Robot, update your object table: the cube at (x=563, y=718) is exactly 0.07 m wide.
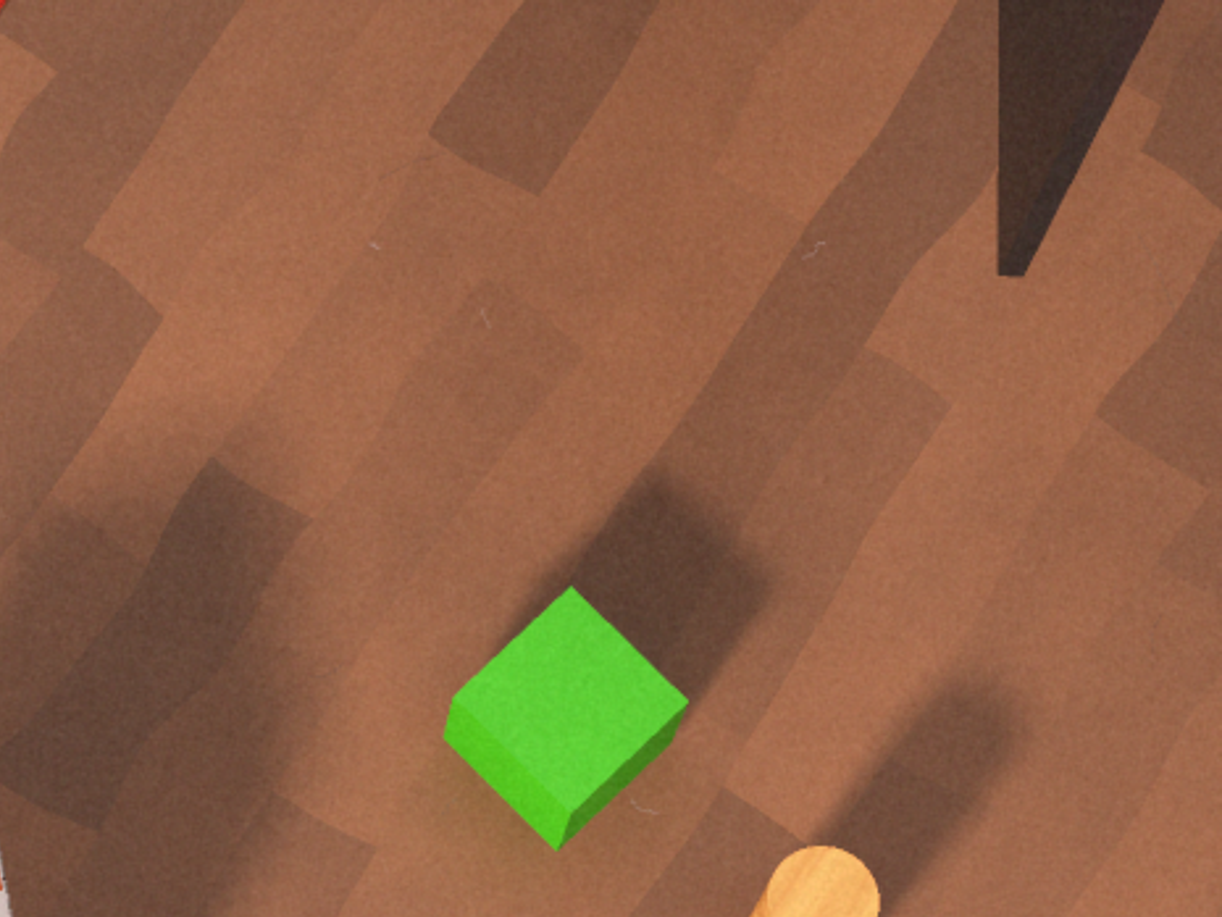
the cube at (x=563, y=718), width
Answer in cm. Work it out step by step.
Physical size ≈ 7.0 cm (given)
There's nothing to calculate: the width is 7.0 cm.
